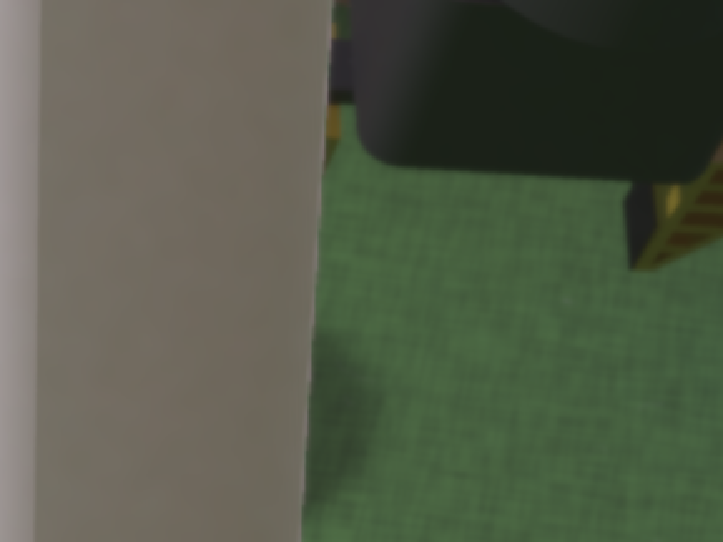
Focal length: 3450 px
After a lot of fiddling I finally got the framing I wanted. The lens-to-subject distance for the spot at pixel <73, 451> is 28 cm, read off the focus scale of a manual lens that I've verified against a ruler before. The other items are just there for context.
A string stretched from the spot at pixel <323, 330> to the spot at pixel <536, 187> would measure 6.4 cm.
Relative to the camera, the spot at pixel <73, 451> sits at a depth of 28 cm.
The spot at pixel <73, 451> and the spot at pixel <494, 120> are 26.1 cm apart.
